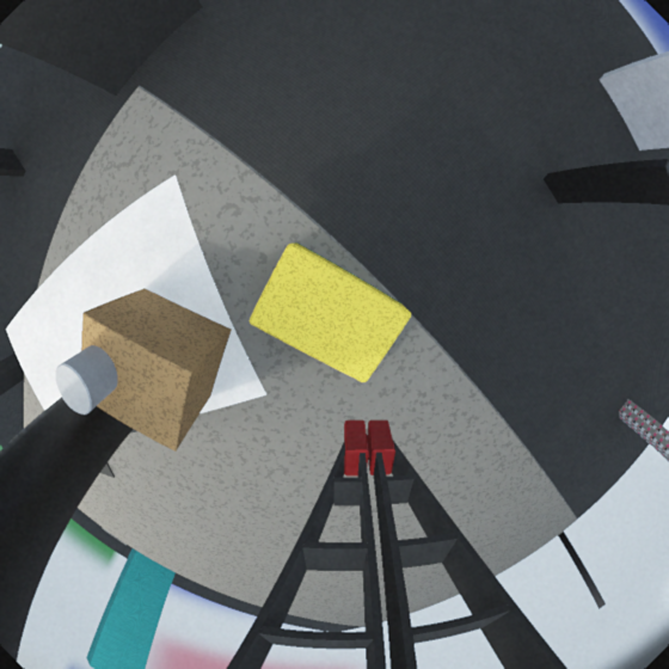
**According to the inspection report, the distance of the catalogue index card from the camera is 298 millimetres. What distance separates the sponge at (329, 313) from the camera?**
That's 202 millimetres.

